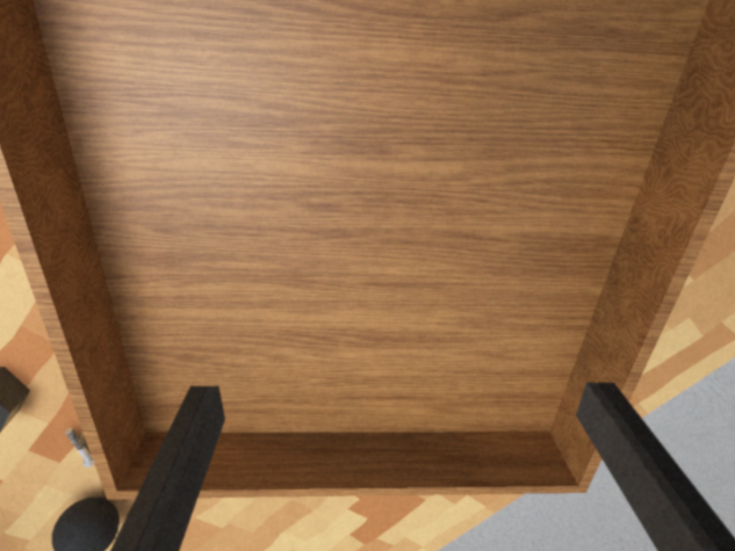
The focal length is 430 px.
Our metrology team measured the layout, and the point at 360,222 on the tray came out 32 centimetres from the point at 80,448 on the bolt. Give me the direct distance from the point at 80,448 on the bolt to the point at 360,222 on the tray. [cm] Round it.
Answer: 32 centimetres
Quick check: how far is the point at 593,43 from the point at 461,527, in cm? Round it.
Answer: 47 centimetres
